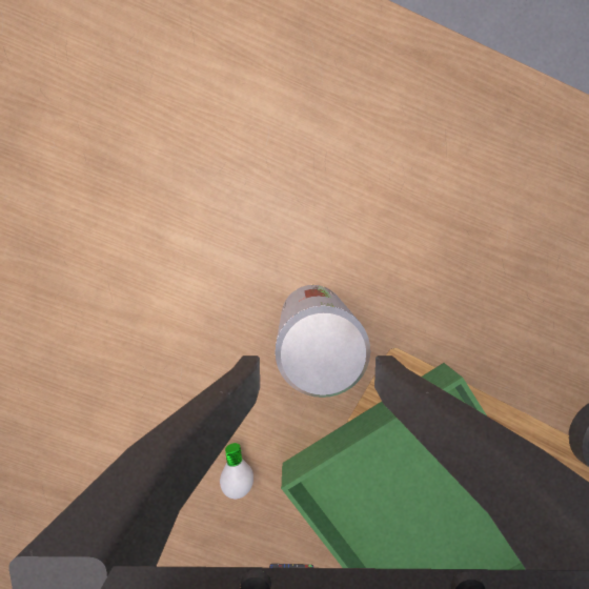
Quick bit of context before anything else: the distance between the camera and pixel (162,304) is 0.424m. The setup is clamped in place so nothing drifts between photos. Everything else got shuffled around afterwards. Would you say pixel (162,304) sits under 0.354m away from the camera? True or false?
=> false
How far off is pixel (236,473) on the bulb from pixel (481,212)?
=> 0.473m
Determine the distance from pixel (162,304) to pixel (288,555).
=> 0.432m
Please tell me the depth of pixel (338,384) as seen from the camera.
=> 0.277m
